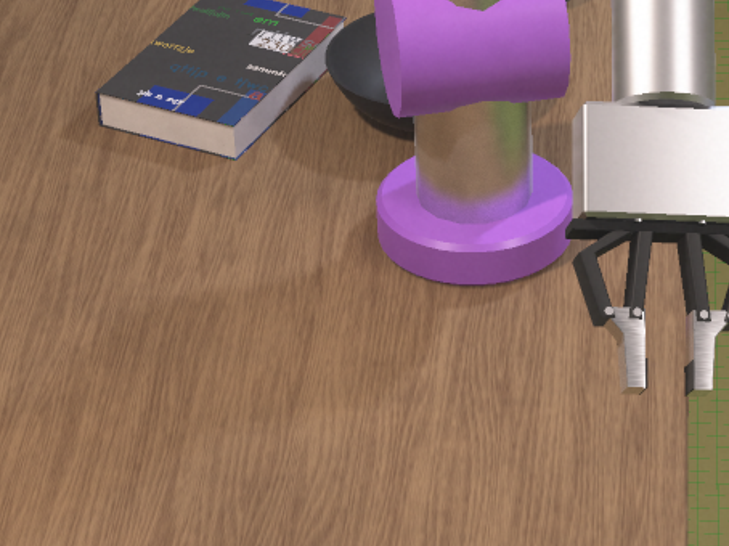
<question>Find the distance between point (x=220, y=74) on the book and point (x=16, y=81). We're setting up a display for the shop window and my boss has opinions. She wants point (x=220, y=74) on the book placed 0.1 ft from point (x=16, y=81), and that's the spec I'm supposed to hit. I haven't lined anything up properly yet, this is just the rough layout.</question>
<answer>0.6 ft</answer>
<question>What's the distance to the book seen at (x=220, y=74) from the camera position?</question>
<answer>7.2 ft</answer>
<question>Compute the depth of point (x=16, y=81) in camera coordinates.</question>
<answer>7.4 ft</answer>
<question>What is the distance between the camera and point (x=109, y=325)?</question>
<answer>6.5 ft</answer>
